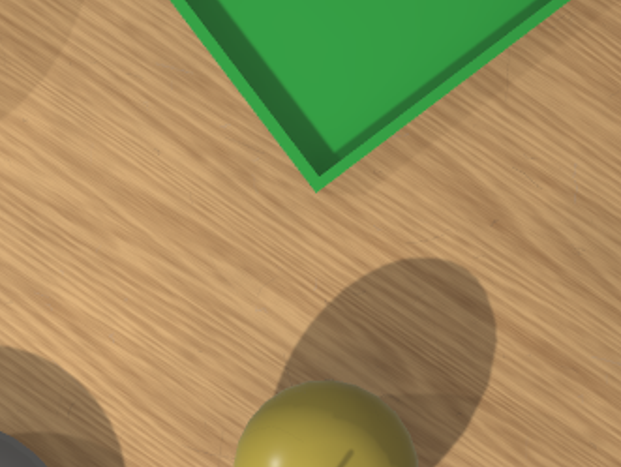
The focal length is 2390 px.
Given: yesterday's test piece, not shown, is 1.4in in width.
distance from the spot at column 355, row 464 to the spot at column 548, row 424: 4.6in
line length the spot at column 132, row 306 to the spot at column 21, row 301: 2in
